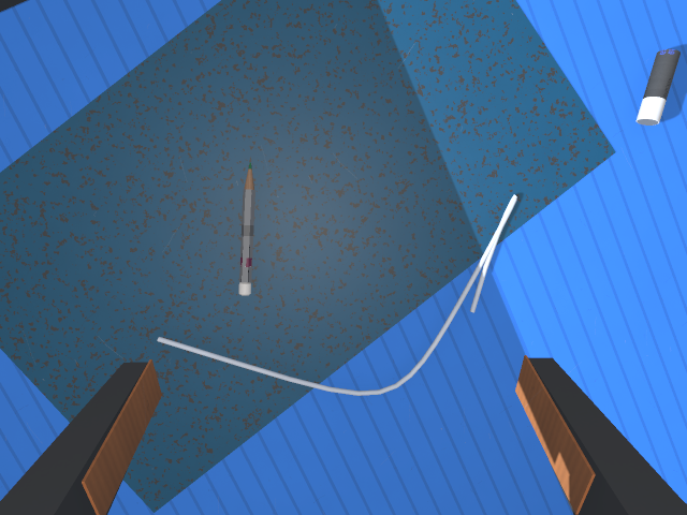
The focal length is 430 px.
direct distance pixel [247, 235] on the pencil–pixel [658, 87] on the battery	30.7 centimetres.
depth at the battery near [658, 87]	30.3 centimetres.
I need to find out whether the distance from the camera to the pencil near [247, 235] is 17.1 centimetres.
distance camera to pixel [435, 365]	32.3 centimetres.
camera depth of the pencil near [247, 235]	29.6 centimetres.
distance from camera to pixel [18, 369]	30.1 centimetres.
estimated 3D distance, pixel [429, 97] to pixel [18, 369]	34.7 centimetres.
